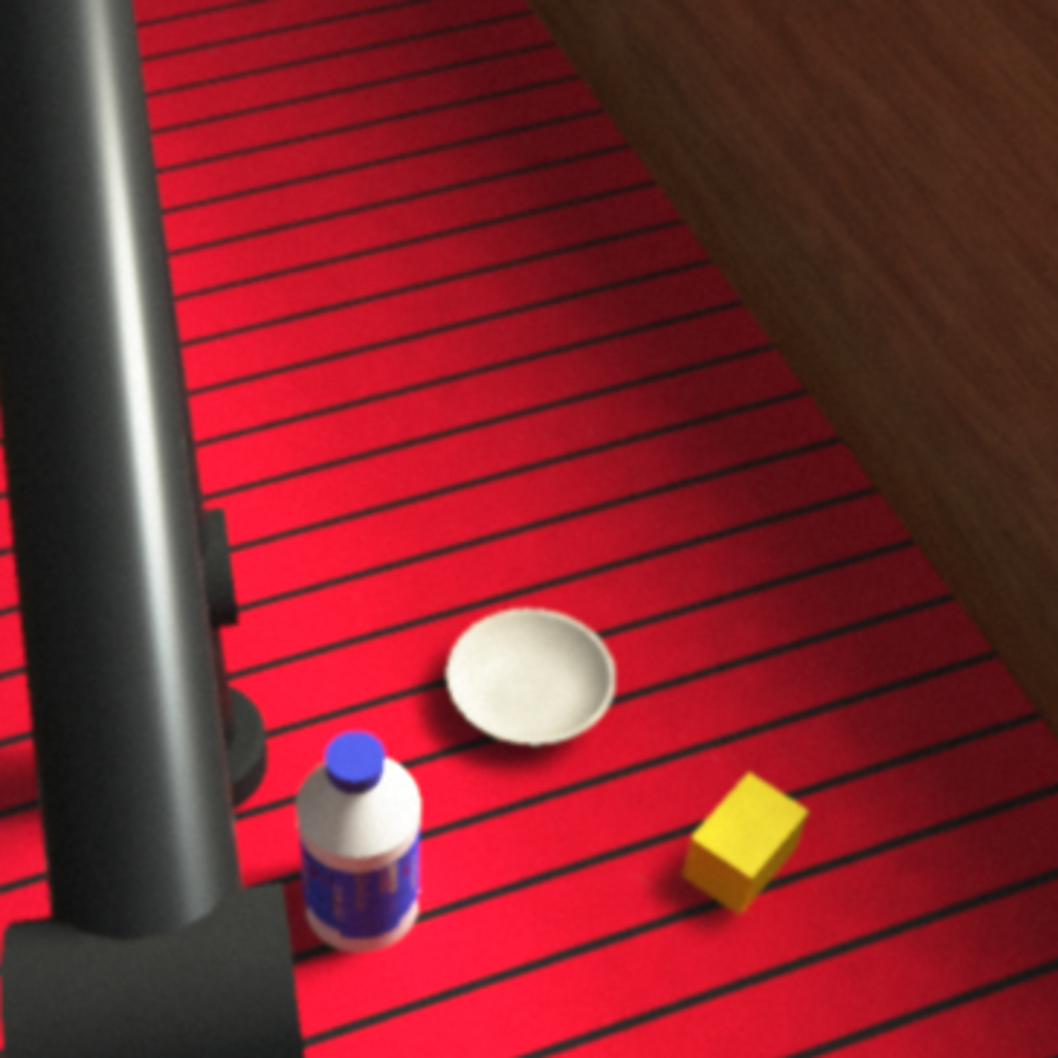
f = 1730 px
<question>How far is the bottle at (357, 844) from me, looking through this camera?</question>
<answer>~88.2 cm.</answer>
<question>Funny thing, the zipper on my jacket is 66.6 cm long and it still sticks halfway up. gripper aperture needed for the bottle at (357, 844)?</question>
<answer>~6 cm.</answer>
